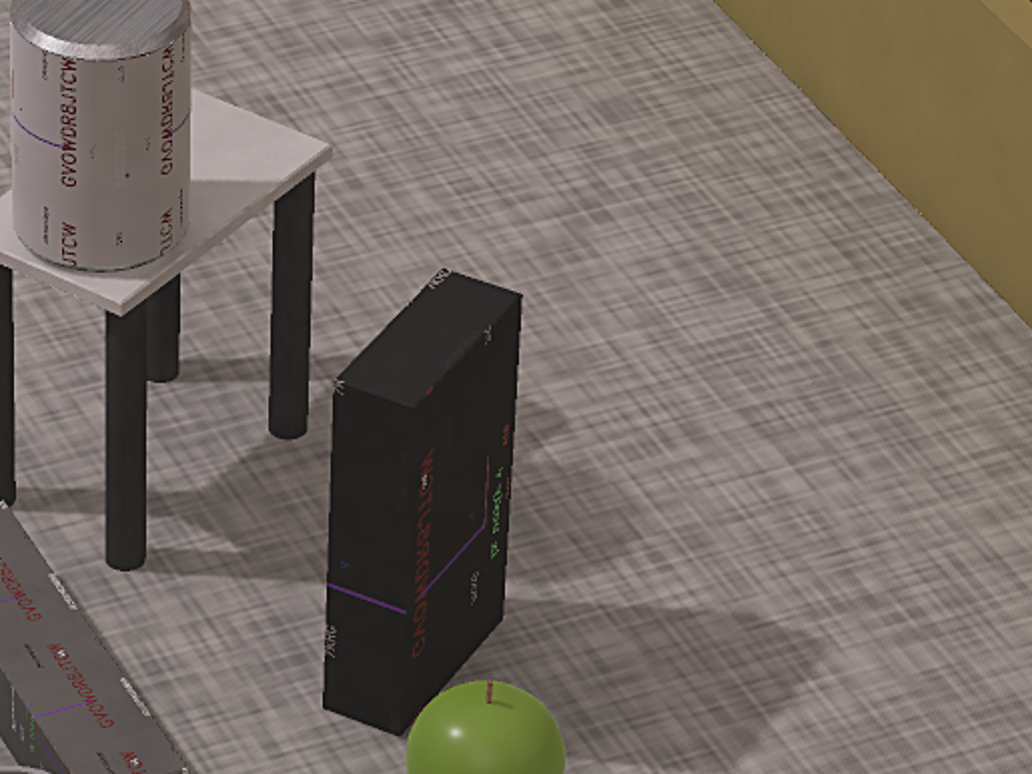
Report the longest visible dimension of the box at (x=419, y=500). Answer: It's about 0.19 meters long.
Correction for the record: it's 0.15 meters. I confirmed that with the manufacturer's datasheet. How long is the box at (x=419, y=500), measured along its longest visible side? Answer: It's 0.15 meters.
